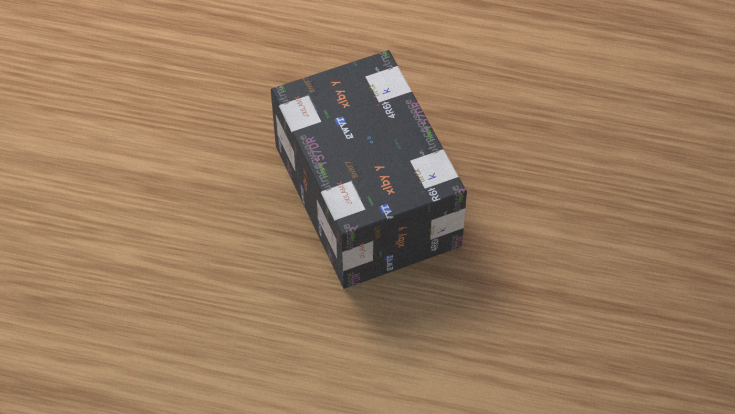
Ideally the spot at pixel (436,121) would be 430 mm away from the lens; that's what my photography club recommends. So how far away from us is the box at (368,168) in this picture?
913 mm

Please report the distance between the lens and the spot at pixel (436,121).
1010 mm

